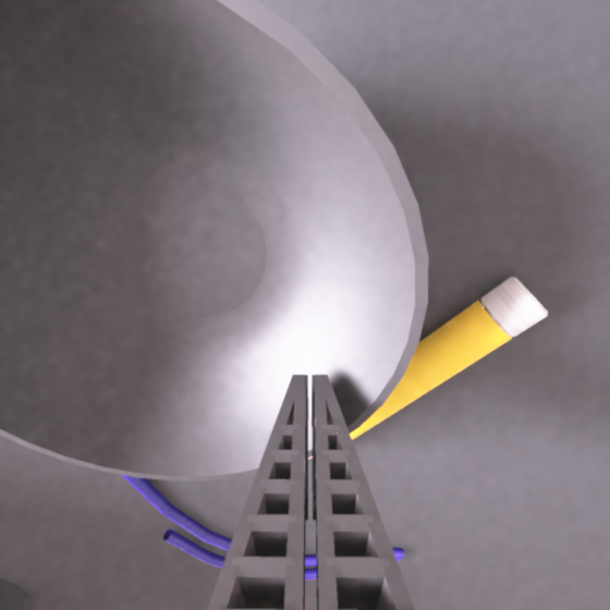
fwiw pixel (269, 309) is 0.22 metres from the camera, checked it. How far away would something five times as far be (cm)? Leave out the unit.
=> 110
